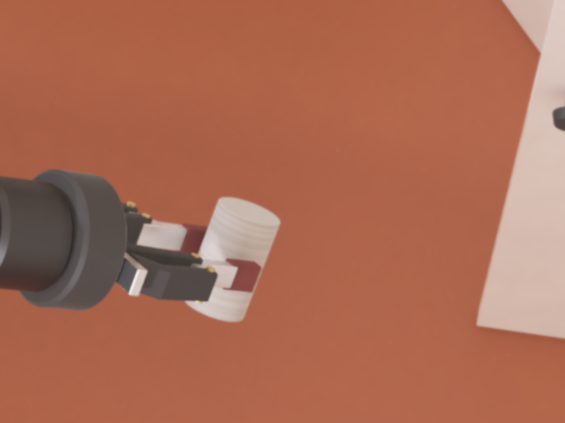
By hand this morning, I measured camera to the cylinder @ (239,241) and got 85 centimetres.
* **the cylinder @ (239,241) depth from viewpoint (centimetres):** 85
